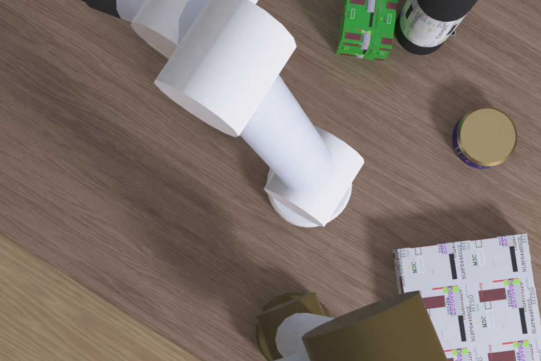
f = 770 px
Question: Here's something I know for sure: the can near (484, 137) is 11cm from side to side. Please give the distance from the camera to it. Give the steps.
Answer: True span ≈ 11.0 cm (your figure)
Opposite edges: (455, 152), (513, 123)
Span in pixels = √((513 - 455)² + (152 - 123)²) = 65 px
Depth = focal length × true span / span in pixels = 770 × 11.0 / 65 = 130.3 cm
